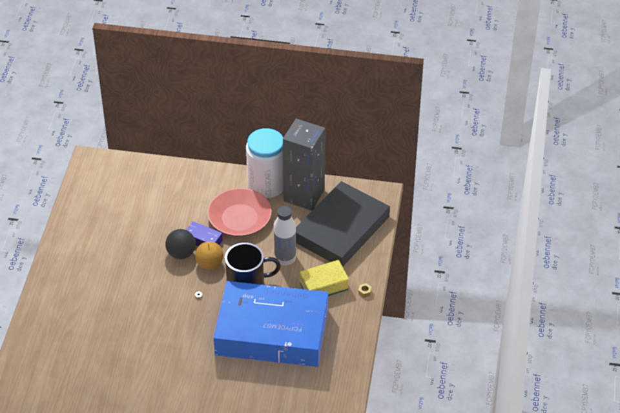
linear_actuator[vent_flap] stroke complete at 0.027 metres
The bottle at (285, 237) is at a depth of 3.37 metres.
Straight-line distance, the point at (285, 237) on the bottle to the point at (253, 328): 0.23 metres.
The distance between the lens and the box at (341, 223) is 3.47 metres.
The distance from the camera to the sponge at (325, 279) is 3.36 metres.
